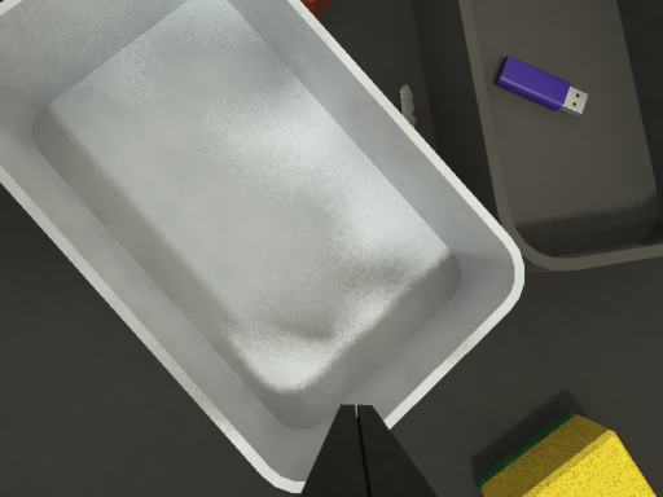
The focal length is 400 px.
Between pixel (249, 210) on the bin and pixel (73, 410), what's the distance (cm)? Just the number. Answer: 13
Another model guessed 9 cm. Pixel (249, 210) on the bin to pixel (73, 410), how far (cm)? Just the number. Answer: 13
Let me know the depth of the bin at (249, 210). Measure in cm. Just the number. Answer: 20
